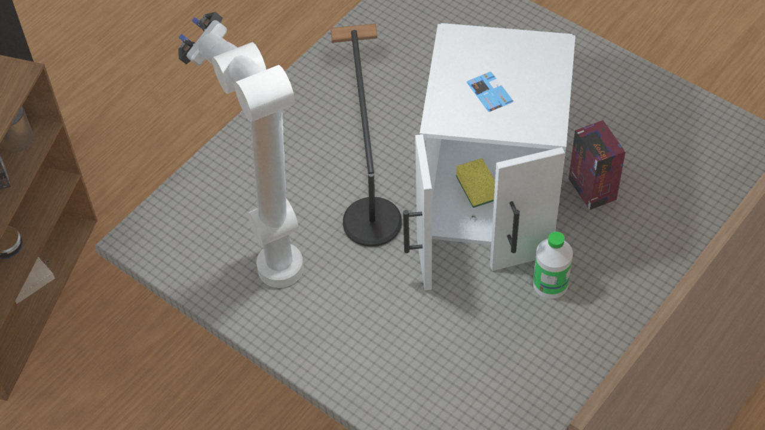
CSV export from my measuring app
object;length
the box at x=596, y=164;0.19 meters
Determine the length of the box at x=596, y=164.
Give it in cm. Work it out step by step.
Actual span = 19.0 cm (given)
Answer: 19.0 cm
